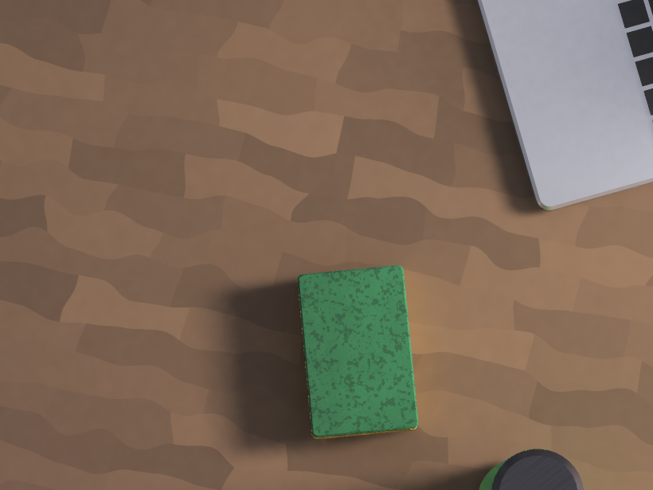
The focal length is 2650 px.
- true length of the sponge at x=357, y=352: 0.1 m
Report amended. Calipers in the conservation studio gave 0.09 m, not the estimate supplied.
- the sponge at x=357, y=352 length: 0.09 m
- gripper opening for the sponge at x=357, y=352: 0.06 m
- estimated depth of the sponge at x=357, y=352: 1.44 m
